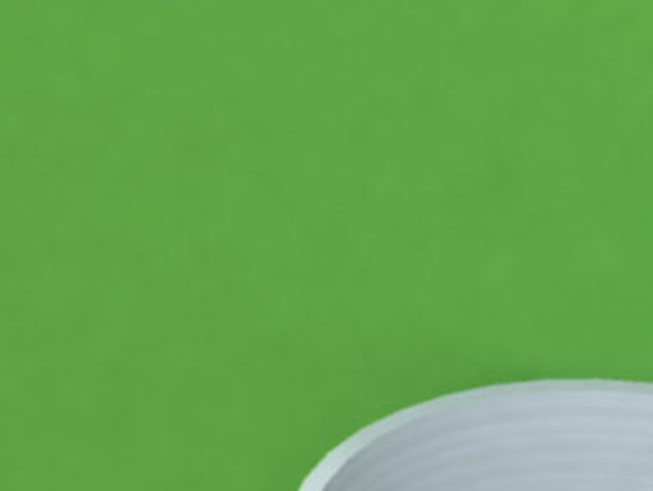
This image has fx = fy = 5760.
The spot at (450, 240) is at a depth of 80 centimetres.
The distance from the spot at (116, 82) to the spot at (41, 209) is 2 centimetres.
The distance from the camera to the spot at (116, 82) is 80 centimetres.
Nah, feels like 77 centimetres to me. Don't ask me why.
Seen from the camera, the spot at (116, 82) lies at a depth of 80 centimetres.
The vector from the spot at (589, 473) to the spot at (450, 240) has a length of 4 centimetres.
